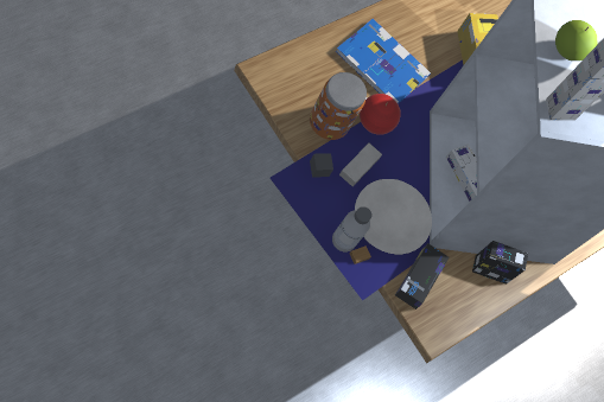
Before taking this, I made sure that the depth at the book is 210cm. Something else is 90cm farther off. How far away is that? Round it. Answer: It works out to 300cm.
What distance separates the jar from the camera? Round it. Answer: It's 189cm away.
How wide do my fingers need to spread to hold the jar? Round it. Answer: 8cm
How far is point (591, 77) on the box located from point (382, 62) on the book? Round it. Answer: Straight line: 73cm.
